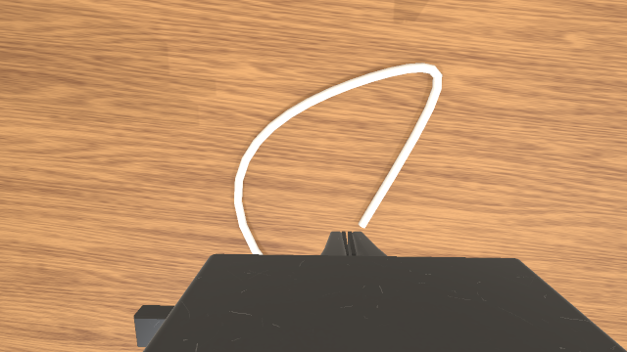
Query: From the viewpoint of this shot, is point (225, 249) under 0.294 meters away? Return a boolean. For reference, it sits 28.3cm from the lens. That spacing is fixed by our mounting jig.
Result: True.
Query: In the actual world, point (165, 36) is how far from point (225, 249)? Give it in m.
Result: Around 0.164 meters.
